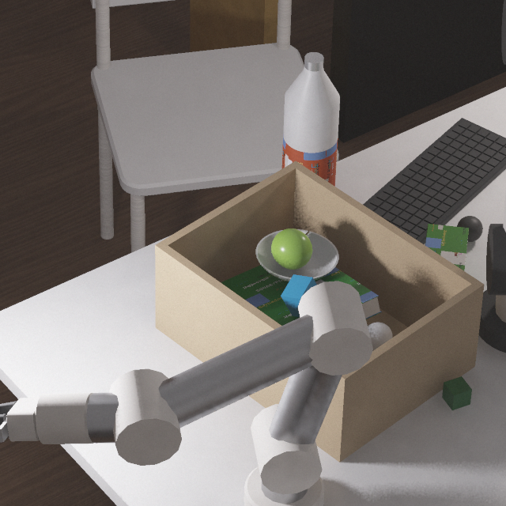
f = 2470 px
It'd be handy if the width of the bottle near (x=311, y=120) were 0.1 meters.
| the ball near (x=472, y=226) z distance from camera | 4.01 meters. |
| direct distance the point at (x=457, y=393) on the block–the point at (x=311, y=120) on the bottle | 0.51 meters. |
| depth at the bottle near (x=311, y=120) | 3.9 meters. |
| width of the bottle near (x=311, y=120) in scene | 0.09 meters. |
